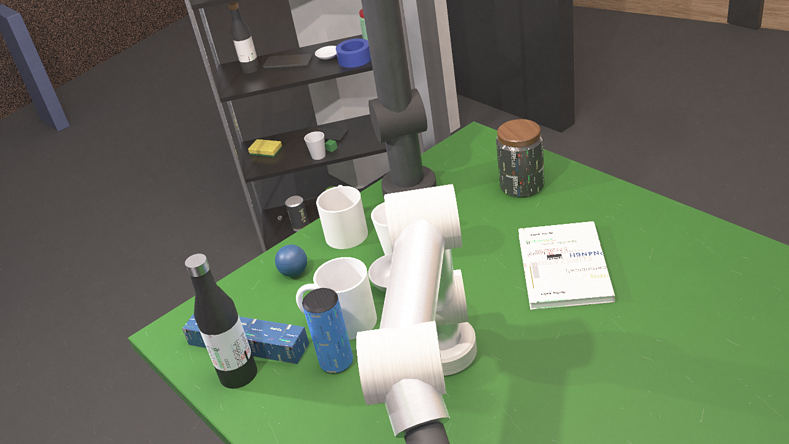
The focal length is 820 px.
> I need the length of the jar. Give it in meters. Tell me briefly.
Probably 0.143 m.
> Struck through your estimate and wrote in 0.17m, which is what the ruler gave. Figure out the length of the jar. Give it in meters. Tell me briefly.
0.17 m.
